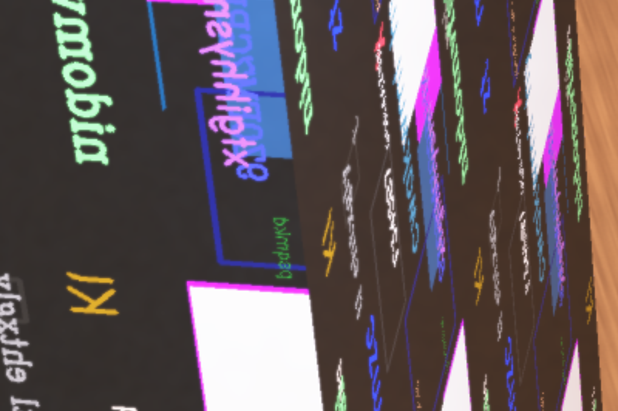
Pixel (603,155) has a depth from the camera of 104.9 centimeters.
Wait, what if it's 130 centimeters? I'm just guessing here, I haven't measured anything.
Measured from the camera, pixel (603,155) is 104.9 centimeters away.
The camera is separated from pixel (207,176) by 67.5 centimeters.
